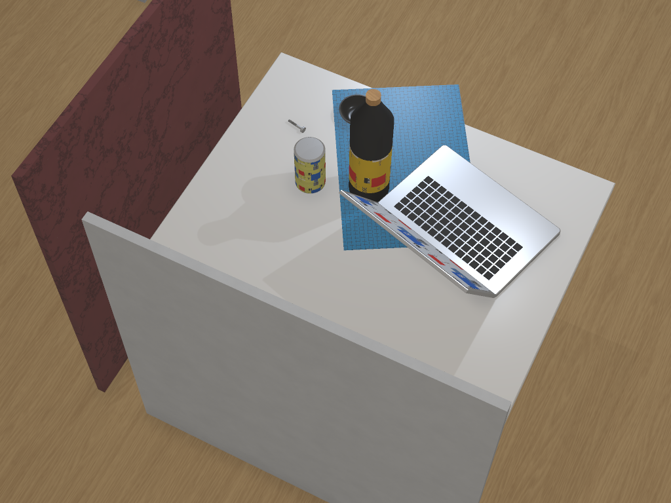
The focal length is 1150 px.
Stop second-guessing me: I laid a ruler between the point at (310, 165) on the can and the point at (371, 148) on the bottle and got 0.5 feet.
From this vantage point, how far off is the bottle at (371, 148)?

7.4 feet

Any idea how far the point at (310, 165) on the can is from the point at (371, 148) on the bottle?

0.5 feet

